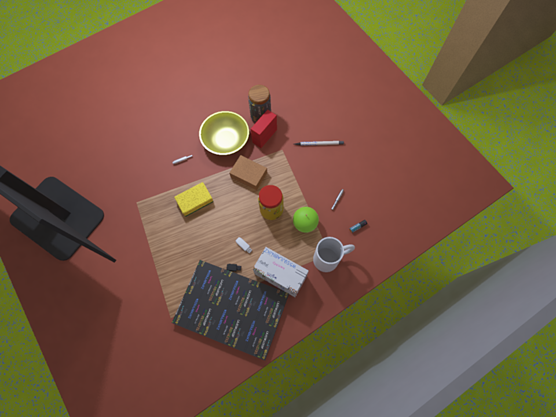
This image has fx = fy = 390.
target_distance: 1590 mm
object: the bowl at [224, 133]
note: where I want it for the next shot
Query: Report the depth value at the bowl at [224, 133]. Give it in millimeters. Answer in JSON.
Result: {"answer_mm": 1176}
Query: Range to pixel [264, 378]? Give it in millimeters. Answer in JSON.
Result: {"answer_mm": 1564}
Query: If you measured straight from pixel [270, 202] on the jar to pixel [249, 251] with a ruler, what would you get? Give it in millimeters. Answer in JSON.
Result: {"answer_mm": 153}
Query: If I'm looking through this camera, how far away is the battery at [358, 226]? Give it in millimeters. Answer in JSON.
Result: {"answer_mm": 1062}
